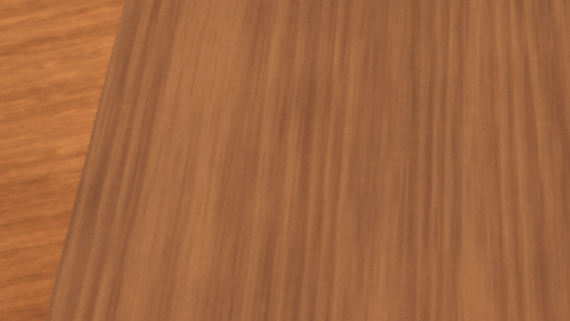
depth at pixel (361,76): 8.9 inches.
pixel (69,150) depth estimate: 69.4 inches.
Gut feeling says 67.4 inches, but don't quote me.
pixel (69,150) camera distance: 69.4 inches.
